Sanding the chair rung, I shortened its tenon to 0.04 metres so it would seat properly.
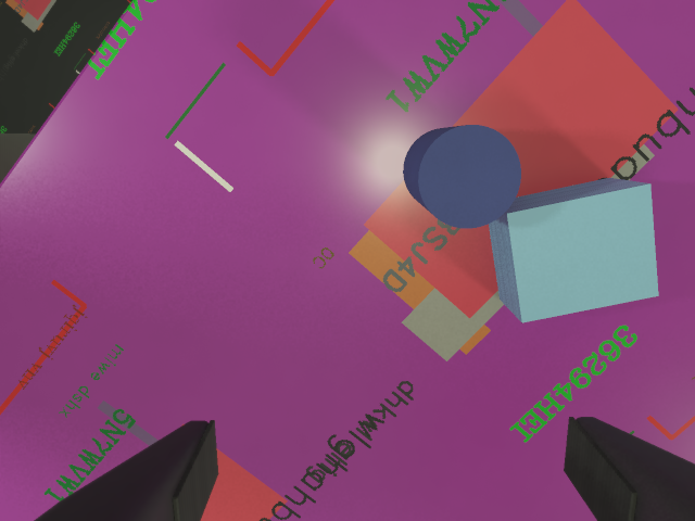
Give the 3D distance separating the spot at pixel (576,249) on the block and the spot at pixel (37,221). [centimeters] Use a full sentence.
Measured in 3D, the distance from the spot at pixel (576,249) on the block to the spot at pixel (37,221) is 25.6 centimeters.
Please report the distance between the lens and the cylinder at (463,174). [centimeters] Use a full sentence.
Relative to the camera, the cylinder at (463,174) sits at a depth of 19.2 centimeters.
